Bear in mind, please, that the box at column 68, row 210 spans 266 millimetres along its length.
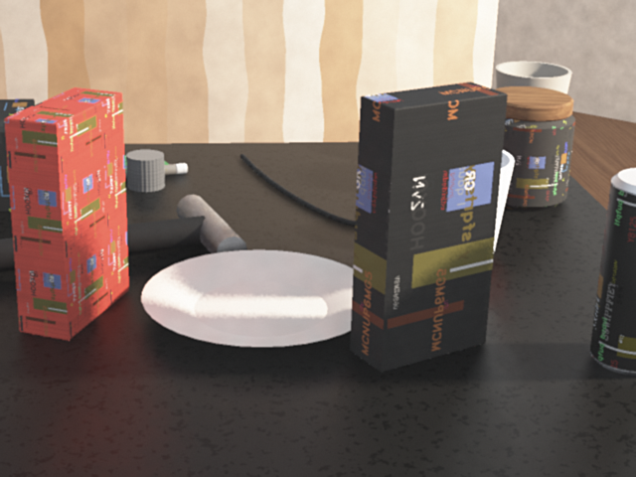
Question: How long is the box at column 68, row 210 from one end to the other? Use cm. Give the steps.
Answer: Actual span = 26.6 cm (as stated)
No estimate is needed, so the answer is 26.6 cm.
